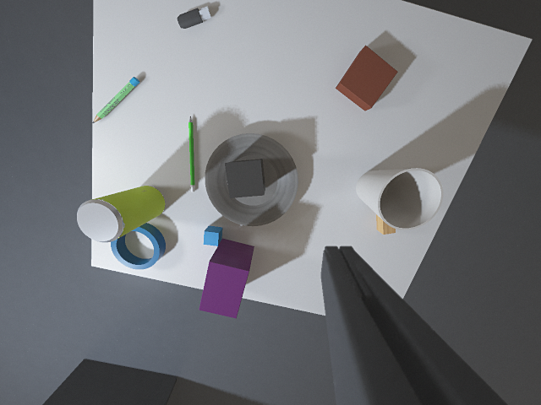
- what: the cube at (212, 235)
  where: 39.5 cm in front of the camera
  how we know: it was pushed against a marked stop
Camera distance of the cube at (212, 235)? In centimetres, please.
Depth: 39.5 cm.
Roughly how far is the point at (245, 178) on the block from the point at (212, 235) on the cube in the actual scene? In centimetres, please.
14.7 cm
